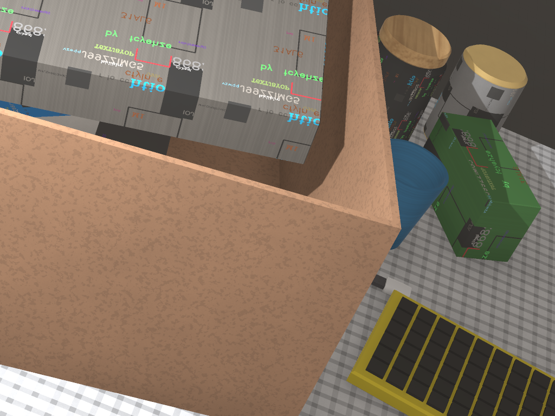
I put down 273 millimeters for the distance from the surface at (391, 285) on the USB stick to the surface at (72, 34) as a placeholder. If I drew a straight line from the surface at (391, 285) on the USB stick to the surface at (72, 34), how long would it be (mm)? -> 375
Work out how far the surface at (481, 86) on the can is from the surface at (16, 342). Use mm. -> 609
